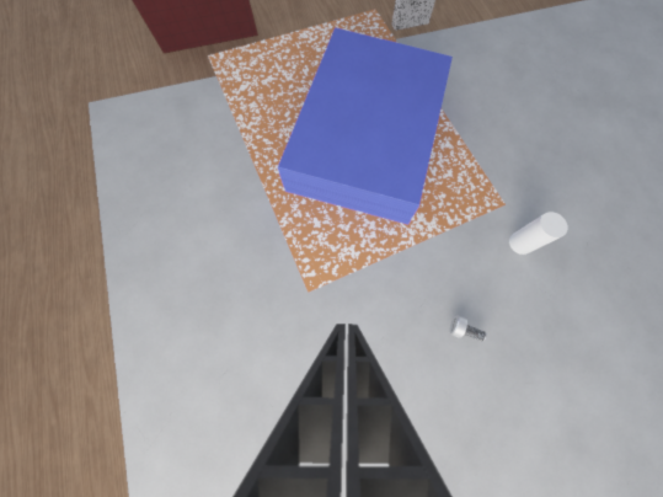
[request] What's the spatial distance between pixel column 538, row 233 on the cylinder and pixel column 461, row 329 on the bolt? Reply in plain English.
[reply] The Euclidean distance from pixel column 538, row 233 on the cylinder to pixel column 461, row 329 on the bolt measures 13.4 cm.
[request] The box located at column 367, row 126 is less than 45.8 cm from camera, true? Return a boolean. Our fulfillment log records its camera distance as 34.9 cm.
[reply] true
